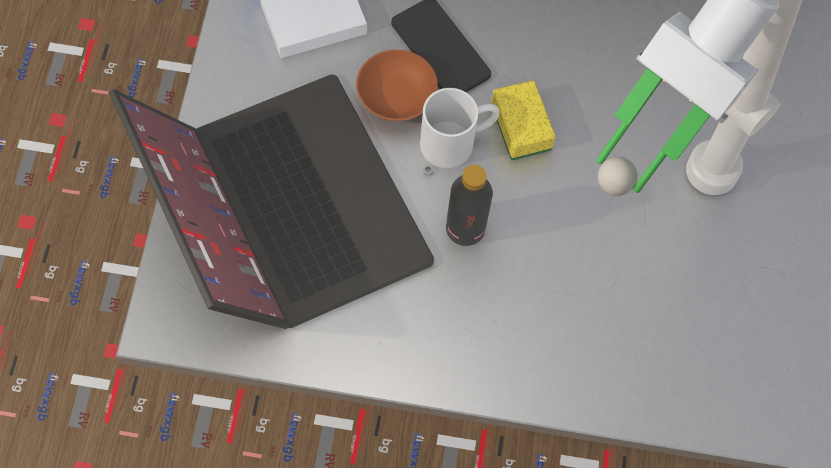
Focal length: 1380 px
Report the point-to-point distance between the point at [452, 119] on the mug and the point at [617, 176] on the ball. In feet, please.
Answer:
1.6
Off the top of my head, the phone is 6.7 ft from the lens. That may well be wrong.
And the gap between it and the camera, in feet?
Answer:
6.5
